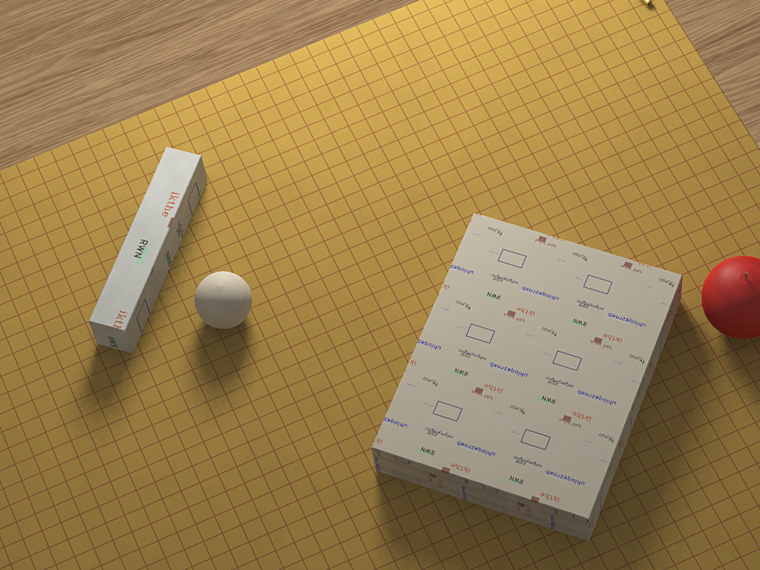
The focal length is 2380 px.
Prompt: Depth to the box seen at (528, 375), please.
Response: 215 cm

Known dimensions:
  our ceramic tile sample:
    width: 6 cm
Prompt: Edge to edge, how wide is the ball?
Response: 5 cm

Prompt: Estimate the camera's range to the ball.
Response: 221 cm

